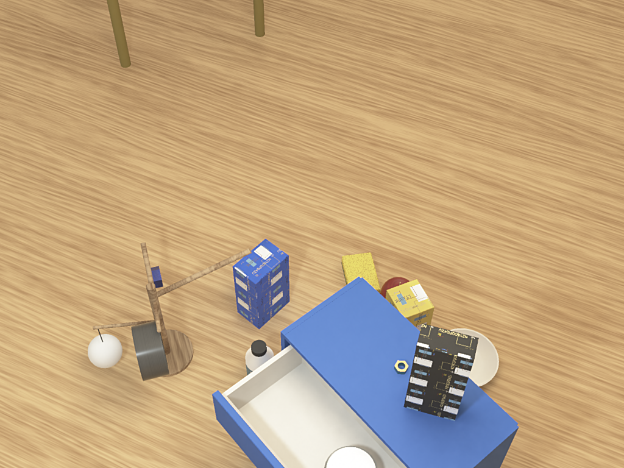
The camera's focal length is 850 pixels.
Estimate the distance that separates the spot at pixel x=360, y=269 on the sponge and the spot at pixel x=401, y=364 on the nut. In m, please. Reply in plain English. approx 0.5m
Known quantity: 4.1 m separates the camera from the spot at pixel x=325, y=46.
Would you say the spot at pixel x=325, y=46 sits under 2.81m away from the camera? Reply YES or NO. NO
